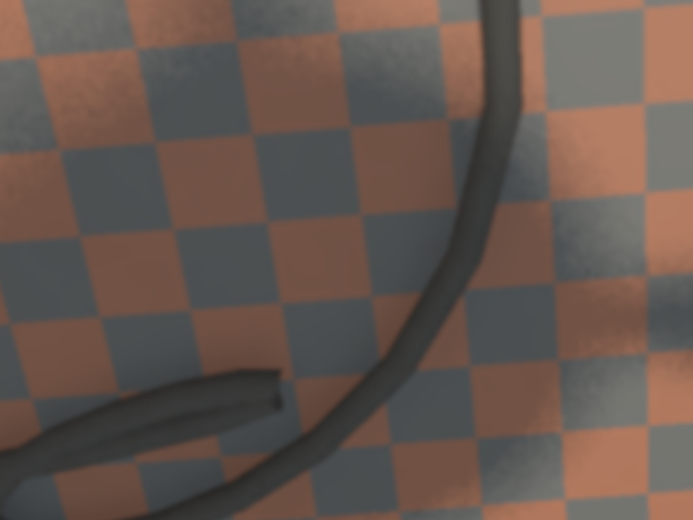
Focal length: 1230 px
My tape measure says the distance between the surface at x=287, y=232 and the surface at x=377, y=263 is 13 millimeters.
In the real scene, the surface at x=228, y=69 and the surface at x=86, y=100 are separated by 19 millimeters, point to point.
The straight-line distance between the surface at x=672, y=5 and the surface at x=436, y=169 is 37 millimeters.
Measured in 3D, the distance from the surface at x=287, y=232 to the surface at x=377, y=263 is 13 millimeters.
